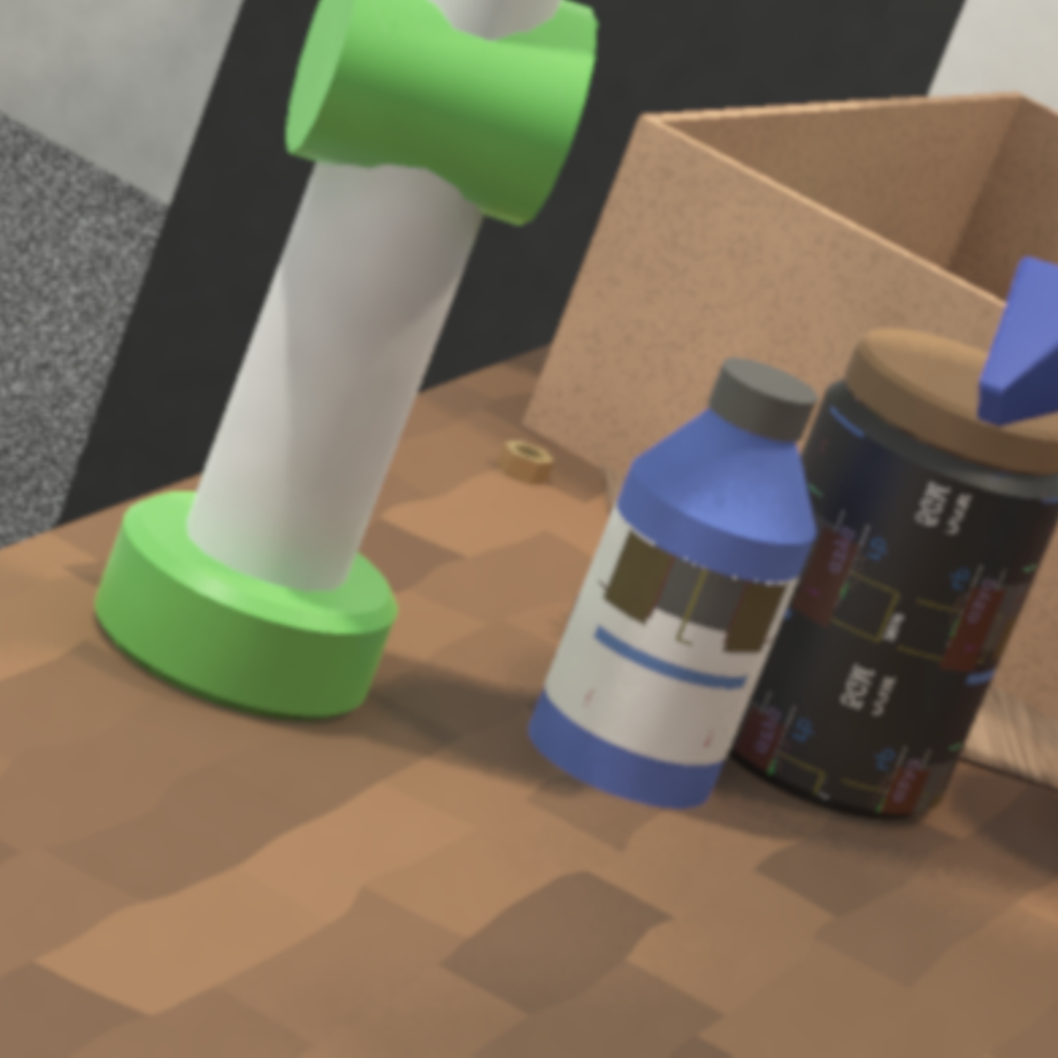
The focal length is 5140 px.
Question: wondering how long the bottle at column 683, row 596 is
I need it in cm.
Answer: Approximately 13 centimetres.

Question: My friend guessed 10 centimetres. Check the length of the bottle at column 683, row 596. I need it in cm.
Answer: Roughly 13 centimetres at its longest.

